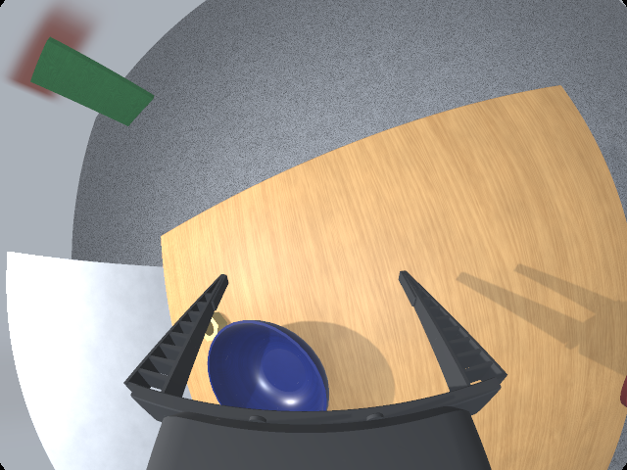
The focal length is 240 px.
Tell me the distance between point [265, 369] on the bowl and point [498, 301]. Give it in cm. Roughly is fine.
29 cm
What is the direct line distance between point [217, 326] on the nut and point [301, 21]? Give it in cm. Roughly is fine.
193 cm
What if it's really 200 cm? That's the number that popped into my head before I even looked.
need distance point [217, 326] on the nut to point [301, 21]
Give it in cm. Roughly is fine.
193 cm
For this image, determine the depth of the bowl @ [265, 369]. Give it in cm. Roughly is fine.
28 cm
